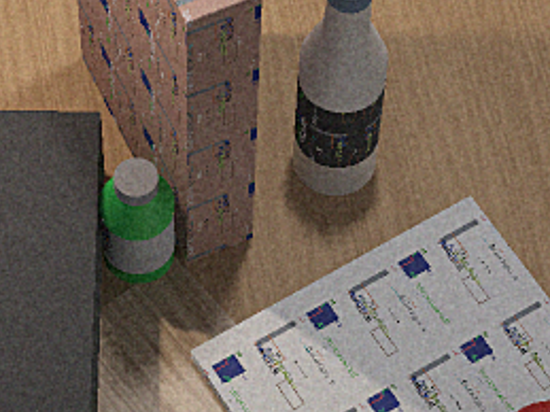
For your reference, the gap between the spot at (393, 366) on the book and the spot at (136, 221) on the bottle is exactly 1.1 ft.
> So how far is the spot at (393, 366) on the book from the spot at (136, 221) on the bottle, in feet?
1.1 ft
